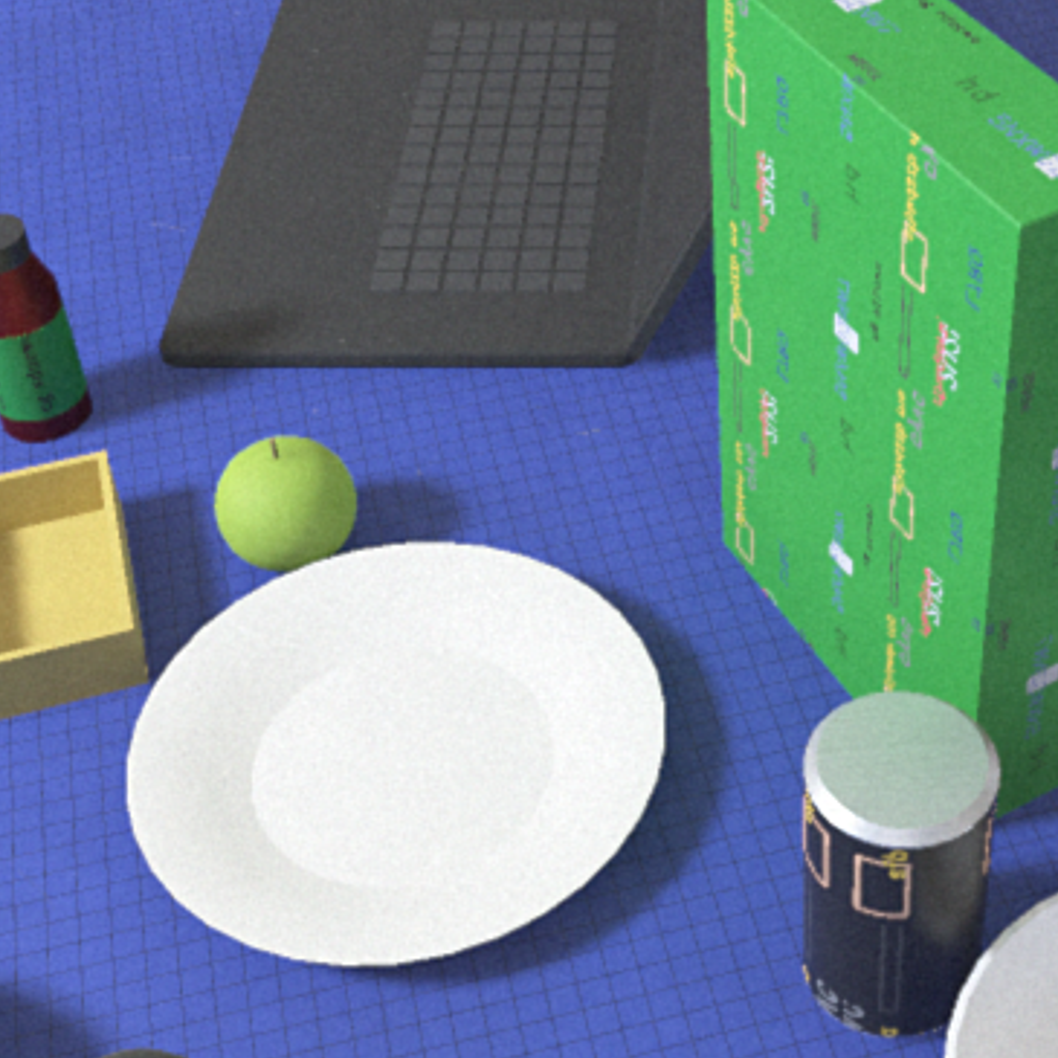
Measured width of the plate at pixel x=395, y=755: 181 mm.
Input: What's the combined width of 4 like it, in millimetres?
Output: It works out to 724 mm.
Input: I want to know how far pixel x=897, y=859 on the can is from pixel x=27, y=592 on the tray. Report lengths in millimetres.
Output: Straight line: 382 mm.
